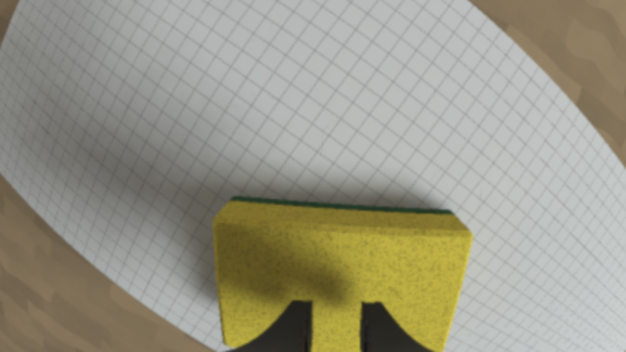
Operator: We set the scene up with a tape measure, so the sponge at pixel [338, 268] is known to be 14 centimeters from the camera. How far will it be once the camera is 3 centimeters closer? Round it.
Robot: Going by the figure you gave, it's 11 centimeters.
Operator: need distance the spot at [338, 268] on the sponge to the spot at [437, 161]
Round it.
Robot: 7 centimeters
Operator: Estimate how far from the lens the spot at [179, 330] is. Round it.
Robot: Depth: 19 centimeters.
